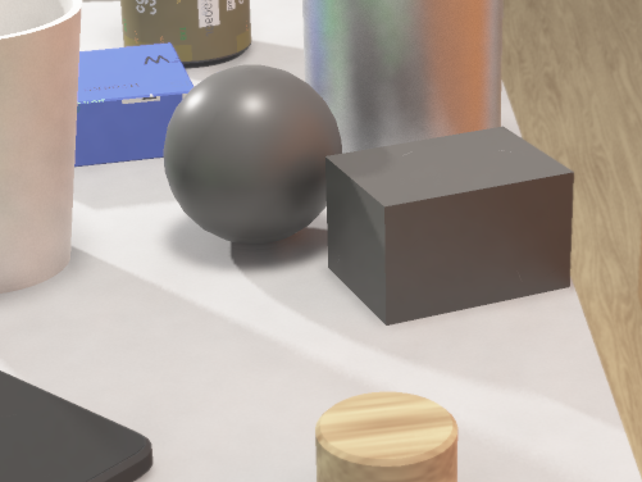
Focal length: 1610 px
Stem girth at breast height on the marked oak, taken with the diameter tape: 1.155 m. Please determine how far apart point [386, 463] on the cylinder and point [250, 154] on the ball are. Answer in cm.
17.8 centimeters.
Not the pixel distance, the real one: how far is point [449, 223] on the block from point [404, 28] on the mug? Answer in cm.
11.5 centimeters.
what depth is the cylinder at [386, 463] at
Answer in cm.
42 centimeters.
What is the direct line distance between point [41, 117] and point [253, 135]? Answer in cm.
7.4 centimeters.
